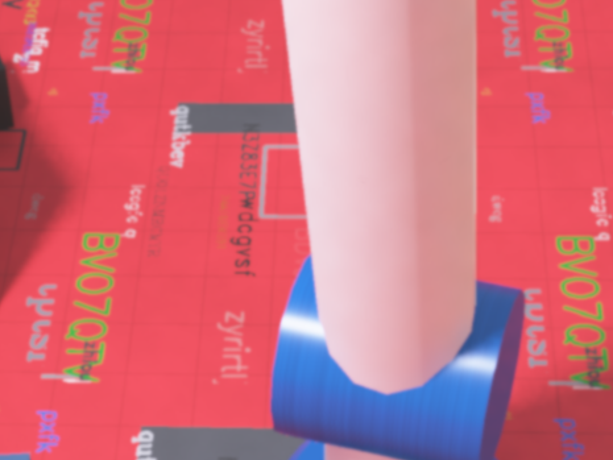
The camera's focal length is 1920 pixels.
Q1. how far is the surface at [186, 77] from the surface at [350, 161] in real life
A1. 16.9 in

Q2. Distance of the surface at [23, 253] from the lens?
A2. 34 in

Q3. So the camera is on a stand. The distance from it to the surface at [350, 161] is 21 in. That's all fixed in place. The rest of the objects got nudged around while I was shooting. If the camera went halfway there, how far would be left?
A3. 10.5 in

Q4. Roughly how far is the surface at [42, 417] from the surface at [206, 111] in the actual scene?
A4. 8.2 in

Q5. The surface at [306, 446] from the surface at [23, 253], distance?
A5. 7.7 in

